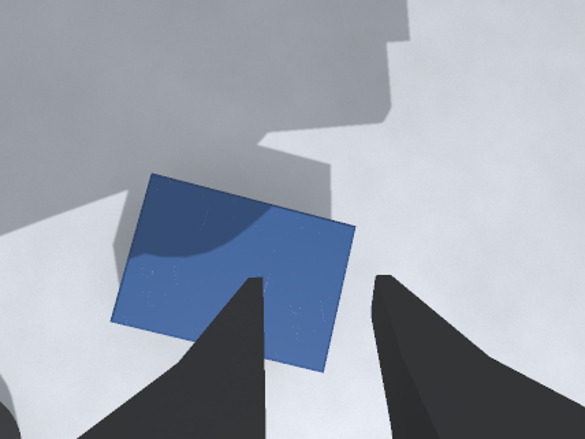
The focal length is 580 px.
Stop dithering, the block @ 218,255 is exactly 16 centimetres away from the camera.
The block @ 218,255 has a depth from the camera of 16 centimetres.
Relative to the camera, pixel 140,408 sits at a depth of 6 centimetres.
